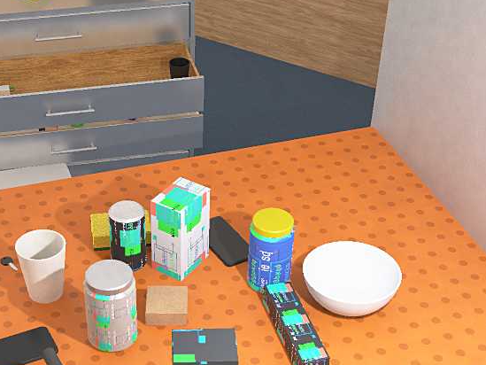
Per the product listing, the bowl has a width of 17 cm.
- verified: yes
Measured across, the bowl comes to 17 cm.
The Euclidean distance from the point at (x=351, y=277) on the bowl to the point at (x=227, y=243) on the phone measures 25 cm.
